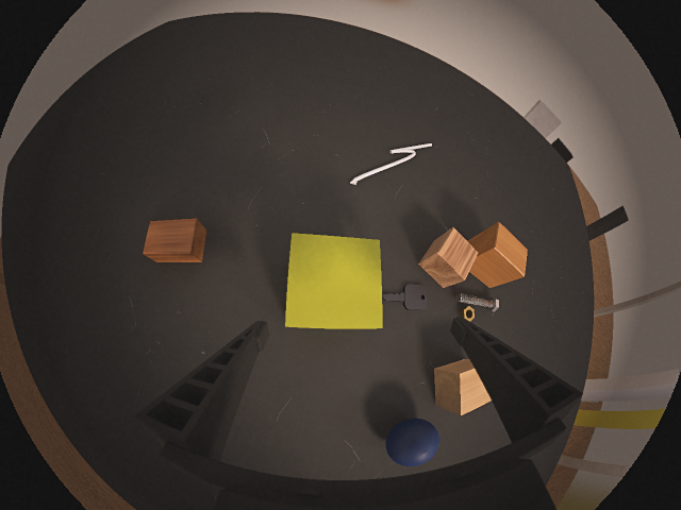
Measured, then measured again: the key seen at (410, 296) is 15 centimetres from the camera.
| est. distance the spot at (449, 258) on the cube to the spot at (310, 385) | 12.1 centimetres |
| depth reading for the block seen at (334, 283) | 10.2 centimetres |
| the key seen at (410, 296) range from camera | 15 centimetres |
